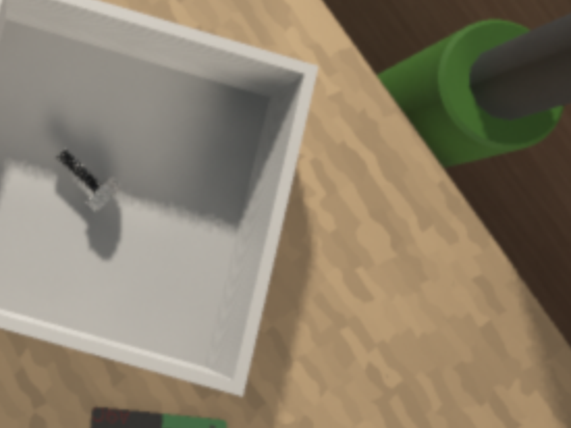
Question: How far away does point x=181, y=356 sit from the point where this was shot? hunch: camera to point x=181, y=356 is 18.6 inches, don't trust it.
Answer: It's 20.9 inches away.

